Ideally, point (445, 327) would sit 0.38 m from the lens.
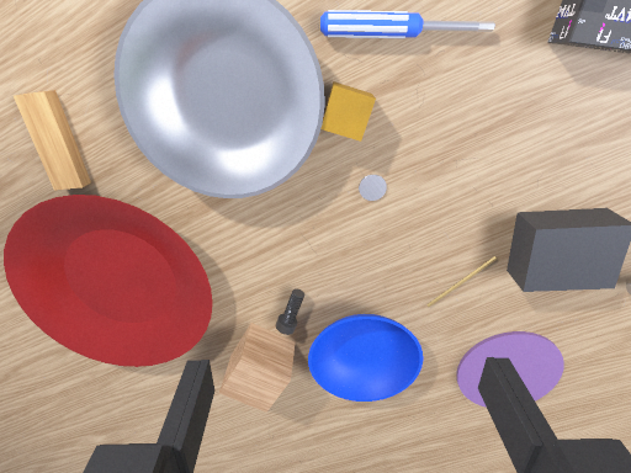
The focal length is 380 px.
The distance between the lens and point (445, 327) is 0.36 m.
